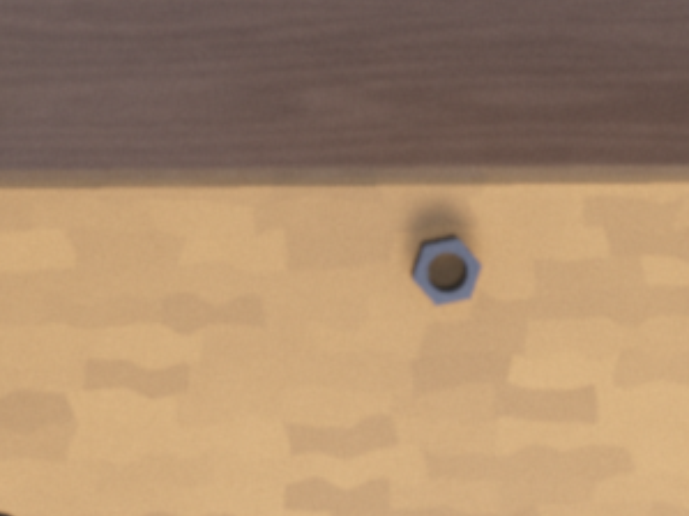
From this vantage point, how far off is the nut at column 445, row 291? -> 0.263 m
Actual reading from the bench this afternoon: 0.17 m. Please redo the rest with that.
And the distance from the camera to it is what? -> 0.17 m
